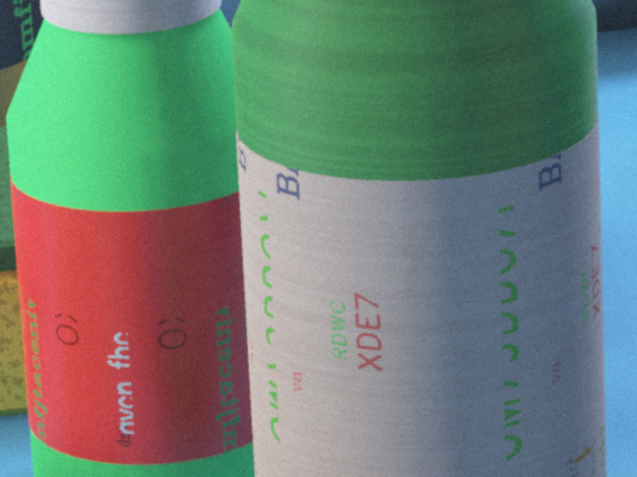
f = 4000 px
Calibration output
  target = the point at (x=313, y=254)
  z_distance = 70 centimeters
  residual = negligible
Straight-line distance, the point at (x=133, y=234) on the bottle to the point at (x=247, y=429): 5.2 centimeters.
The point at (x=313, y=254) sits 70 centimeters from the camera.
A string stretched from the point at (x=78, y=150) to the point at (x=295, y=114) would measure 10.9 centimeters.
